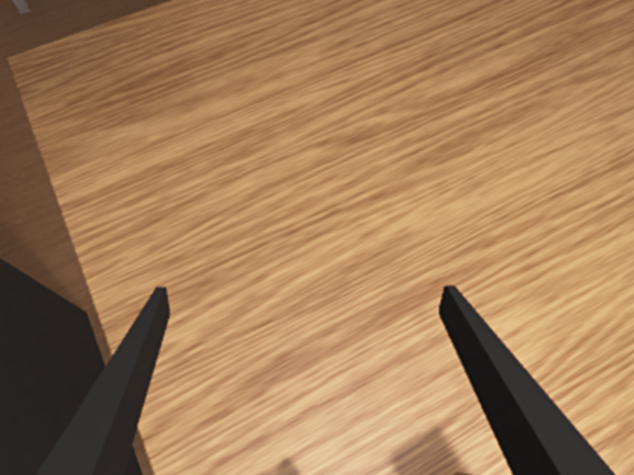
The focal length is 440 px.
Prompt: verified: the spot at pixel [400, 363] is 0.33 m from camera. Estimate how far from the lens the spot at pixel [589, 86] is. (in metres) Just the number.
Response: 0.456

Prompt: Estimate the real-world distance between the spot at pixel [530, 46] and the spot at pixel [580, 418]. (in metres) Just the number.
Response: 0.363

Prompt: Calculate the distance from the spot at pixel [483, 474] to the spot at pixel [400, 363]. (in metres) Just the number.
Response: 0.087

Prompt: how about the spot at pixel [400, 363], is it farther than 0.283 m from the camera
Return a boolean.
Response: true

